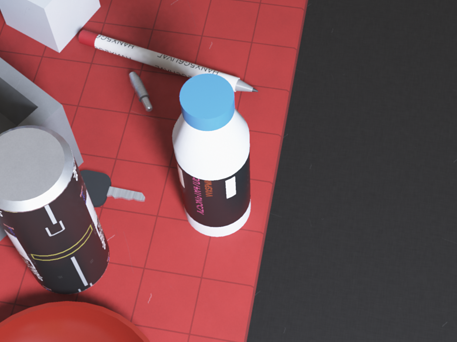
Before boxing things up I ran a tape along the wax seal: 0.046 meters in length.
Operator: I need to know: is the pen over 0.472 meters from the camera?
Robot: Yes.
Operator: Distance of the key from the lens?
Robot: Approximately 0.59 meters.
